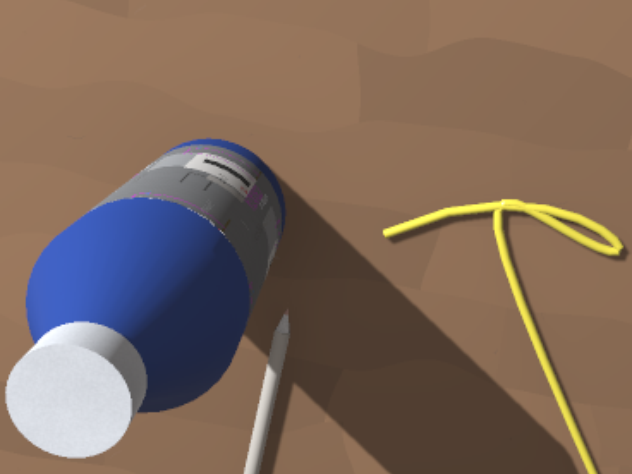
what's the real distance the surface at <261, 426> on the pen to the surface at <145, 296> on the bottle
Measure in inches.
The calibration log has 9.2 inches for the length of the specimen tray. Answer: 7.1 inches
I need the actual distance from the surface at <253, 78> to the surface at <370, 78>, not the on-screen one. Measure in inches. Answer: 1.9 inches
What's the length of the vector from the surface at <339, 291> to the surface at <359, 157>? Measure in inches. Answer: 2.5 inches
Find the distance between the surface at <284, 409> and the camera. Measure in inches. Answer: 15.1 inches
